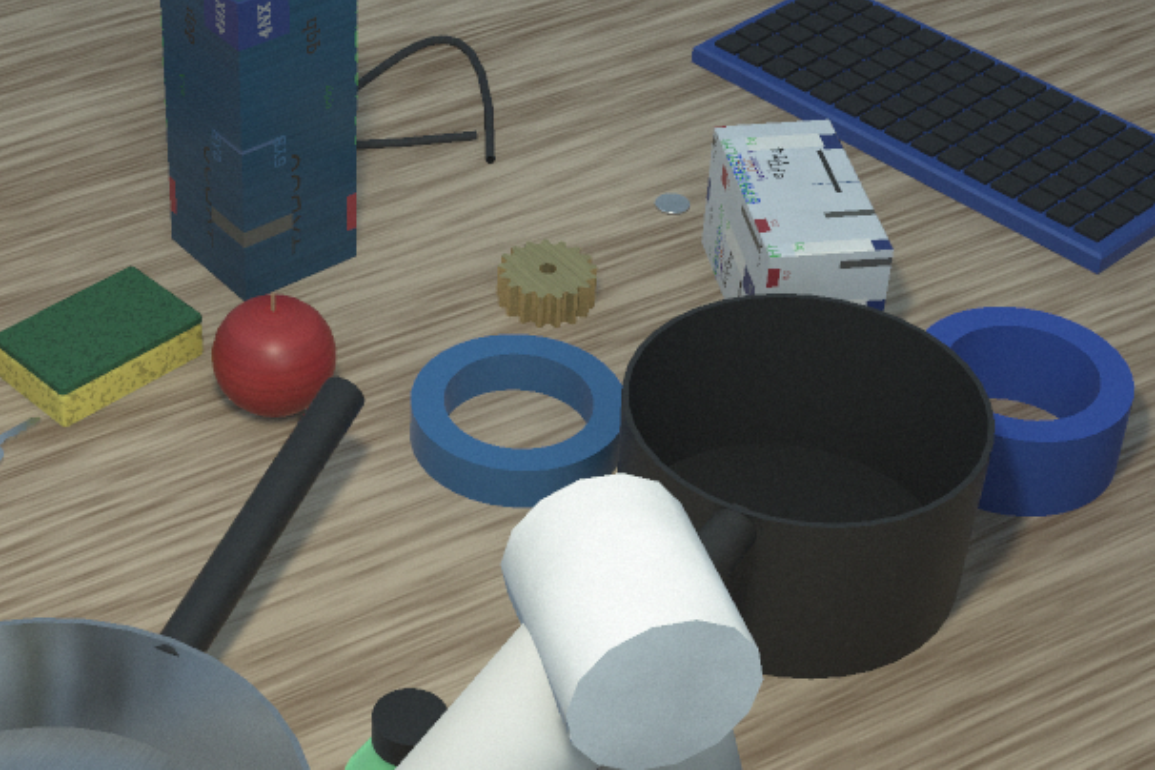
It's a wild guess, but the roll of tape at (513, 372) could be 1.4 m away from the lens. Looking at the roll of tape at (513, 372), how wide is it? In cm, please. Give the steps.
Distance ≈ 126.4 cm
Opposite edges: (410, 420), (618, 420)
Apparent span = 618 − 410 = 208 px
Focal length ≈ 2530 px
Physical span = distance × apparent span ÷ focal length = 126.4 × 208 ÷ 2530 = 10.4 cm
